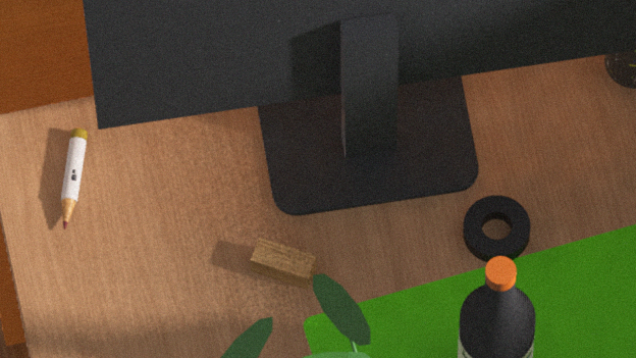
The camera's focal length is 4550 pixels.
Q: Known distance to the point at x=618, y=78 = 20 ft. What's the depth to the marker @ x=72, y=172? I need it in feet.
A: 19.8
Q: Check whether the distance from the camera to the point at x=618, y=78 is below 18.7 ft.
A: no
